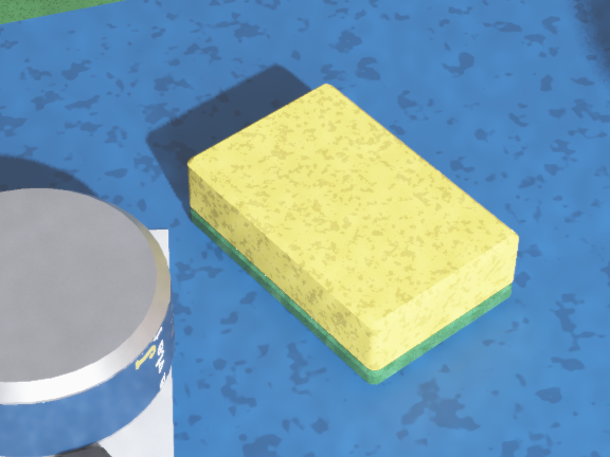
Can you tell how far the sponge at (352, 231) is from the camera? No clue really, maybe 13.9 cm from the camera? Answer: approximately 57.7 cm
